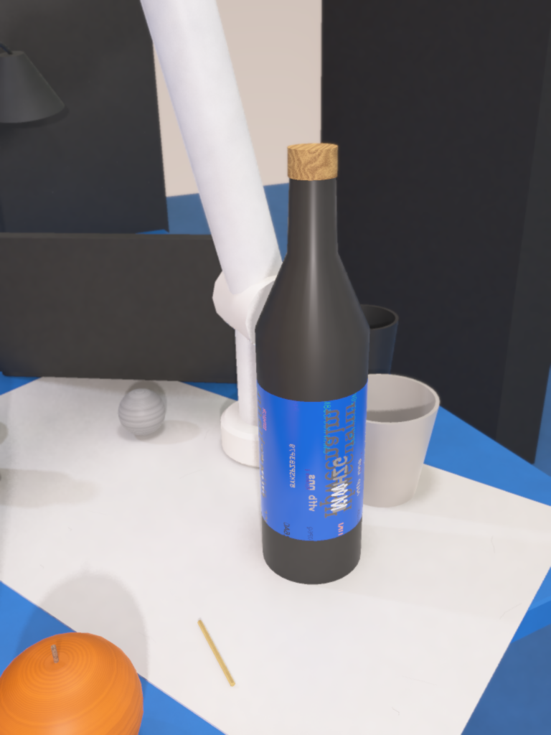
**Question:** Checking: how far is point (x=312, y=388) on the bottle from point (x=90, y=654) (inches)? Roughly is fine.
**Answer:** 8 inches.

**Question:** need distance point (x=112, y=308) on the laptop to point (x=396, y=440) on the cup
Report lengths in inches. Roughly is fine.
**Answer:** 14 inches.

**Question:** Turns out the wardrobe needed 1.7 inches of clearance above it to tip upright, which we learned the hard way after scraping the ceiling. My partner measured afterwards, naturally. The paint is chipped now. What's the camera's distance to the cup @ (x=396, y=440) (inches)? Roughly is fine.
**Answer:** 21 inches.

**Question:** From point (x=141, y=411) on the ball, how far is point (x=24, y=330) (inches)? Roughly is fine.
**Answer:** 8 inches.

